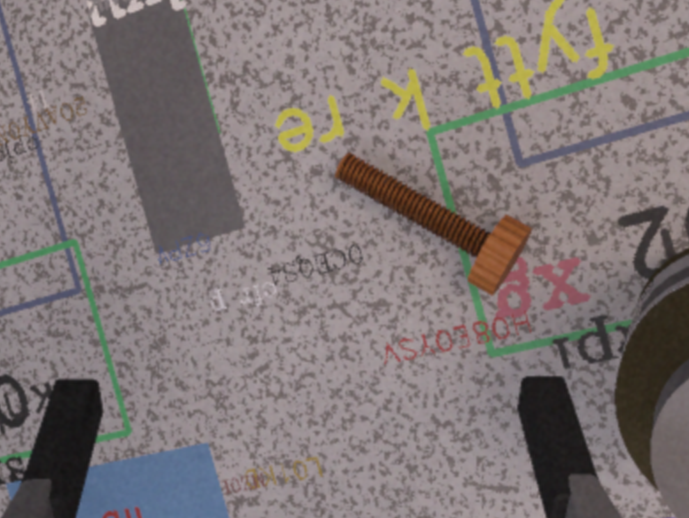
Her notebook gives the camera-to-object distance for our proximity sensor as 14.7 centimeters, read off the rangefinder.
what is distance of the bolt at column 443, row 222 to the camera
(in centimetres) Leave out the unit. 23.8
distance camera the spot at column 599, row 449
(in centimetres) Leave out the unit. 24.5
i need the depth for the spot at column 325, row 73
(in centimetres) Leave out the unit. 25.6
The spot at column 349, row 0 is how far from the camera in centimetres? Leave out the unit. 25.2
